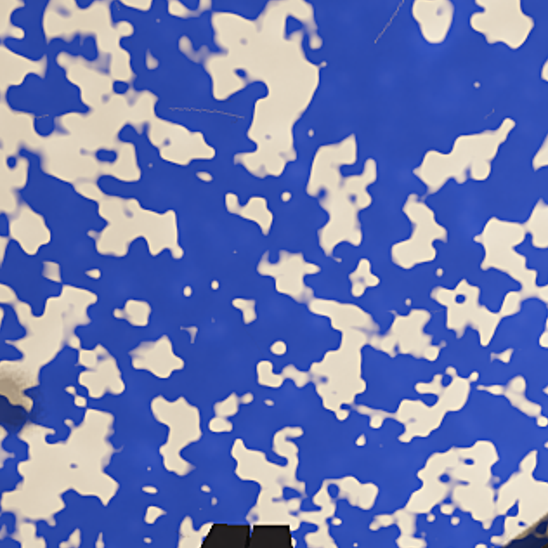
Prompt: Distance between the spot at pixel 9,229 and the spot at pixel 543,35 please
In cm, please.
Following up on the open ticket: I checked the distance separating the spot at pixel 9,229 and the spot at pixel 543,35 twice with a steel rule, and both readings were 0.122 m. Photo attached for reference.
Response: 12.2 cm

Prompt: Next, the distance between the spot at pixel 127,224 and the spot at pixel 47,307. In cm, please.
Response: roughly 2.7 cm

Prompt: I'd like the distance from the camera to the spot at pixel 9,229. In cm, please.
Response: roughly 13.1 cm

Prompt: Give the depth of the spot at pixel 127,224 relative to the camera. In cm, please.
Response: roughly 13 cm

